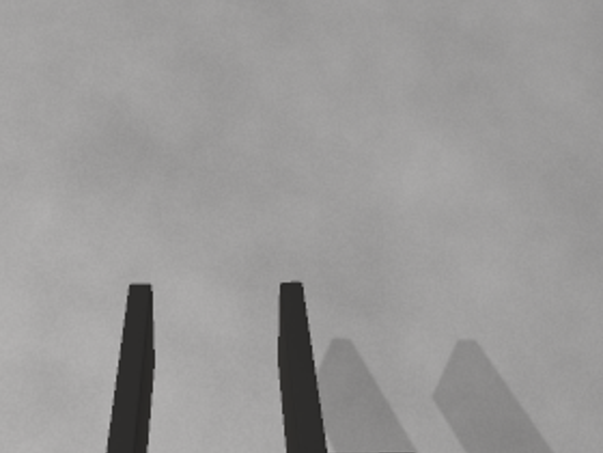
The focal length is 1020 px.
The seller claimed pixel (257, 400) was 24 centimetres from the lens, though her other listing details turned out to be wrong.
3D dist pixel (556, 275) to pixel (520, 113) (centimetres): 5
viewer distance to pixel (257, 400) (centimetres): 25
